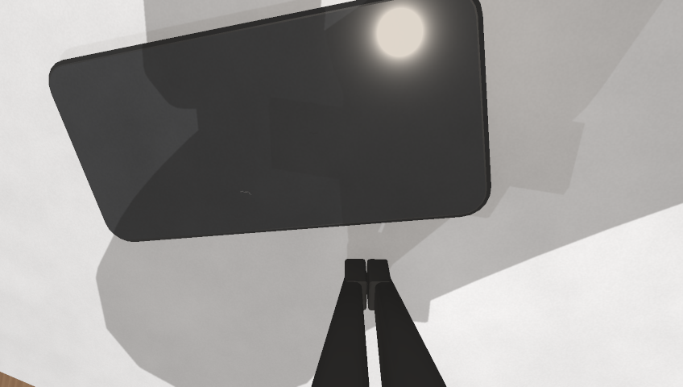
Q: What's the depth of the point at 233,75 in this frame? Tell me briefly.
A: I'd say 13.3 cm.
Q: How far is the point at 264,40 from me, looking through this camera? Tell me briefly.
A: 12.7 cm.
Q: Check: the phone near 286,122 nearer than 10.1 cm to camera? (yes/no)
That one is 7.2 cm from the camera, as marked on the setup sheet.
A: yes
